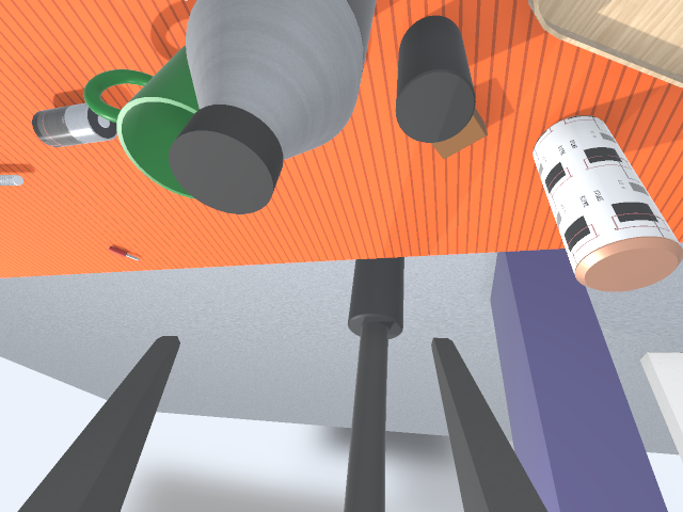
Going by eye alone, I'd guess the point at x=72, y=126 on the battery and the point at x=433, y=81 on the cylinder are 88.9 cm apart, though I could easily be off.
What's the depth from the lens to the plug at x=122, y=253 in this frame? 49.9 cm.
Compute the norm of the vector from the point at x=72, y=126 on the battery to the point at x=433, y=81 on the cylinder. 30.8 cm.
